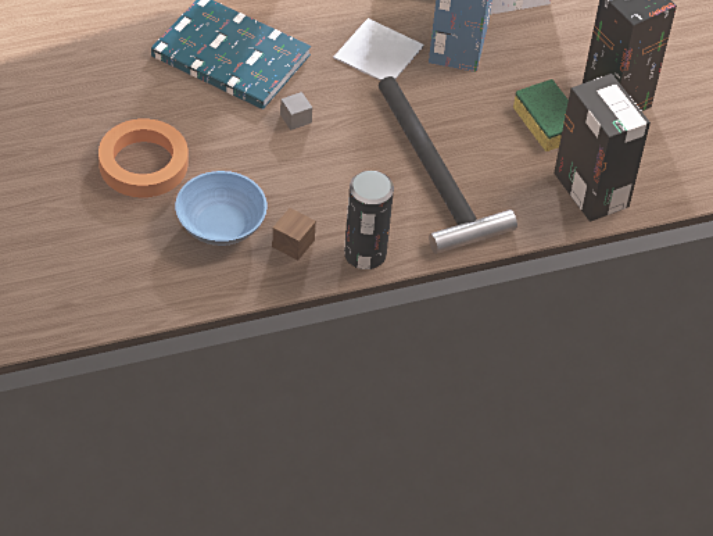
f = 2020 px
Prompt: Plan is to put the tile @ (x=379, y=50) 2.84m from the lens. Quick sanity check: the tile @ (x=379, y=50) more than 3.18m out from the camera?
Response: No

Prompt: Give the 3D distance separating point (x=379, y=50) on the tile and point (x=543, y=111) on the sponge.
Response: Roughly 0.25m

